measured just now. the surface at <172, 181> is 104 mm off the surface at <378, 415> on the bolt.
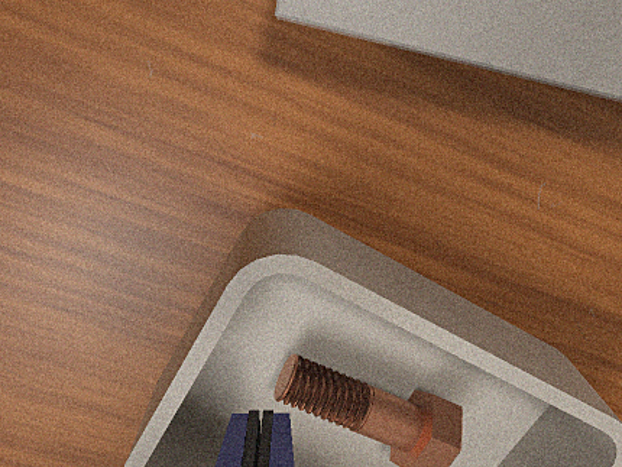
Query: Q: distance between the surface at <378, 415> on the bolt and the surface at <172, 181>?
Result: 104 mm
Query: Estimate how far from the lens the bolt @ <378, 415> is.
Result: It's 190 mm away.
